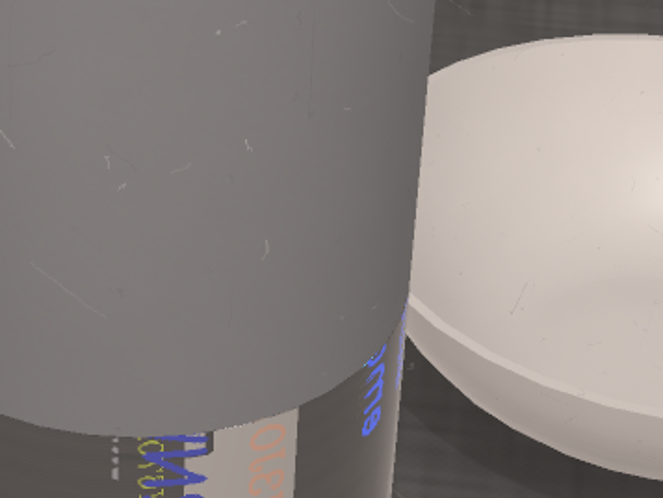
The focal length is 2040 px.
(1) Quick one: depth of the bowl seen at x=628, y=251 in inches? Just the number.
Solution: 23.7
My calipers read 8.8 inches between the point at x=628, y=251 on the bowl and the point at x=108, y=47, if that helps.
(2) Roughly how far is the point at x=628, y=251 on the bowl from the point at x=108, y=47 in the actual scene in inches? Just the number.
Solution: 8.8
